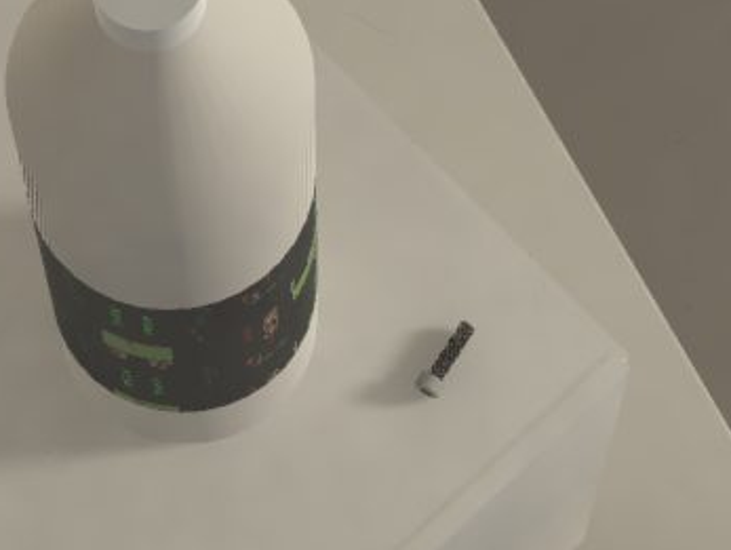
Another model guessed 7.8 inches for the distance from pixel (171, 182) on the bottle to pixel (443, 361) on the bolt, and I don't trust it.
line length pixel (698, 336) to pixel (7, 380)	46.4 inches.
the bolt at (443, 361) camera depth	51 inches.
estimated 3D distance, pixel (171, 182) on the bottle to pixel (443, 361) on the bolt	10.1 inches.
